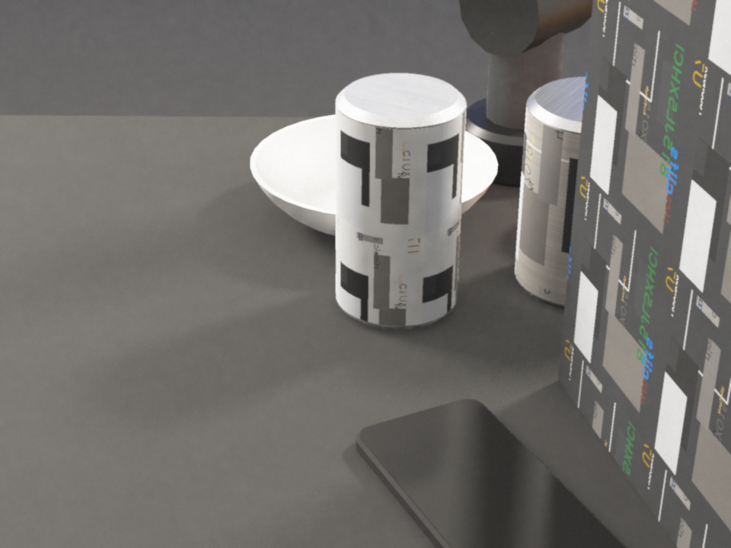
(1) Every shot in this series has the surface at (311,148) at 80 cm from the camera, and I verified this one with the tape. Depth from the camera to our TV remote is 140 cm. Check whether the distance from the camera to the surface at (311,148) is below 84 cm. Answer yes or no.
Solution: yes
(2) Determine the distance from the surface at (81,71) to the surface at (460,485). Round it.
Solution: 222 cm
